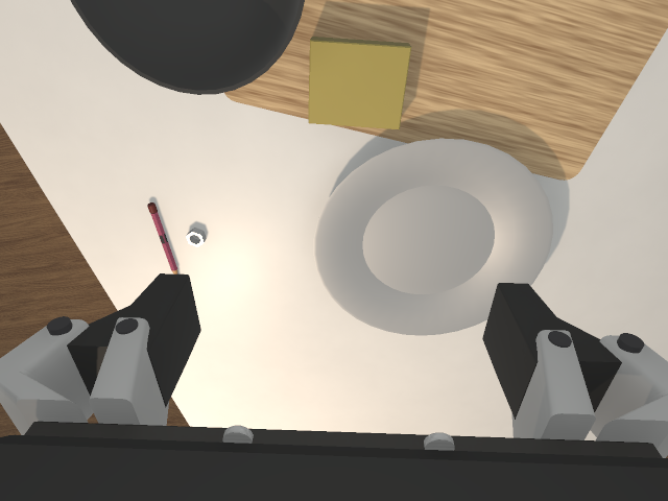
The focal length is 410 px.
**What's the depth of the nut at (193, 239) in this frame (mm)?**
415 millimetres

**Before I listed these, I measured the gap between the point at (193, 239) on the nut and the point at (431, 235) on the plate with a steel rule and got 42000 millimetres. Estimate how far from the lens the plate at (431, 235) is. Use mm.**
398 millimetres

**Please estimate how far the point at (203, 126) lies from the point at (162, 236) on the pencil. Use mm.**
123 millimetres

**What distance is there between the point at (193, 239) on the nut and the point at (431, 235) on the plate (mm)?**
It looks closer to 237 millimetres, so I'd double-check that 42000 millimetres.

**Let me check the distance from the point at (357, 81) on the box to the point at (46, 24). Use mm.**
241 millimetres

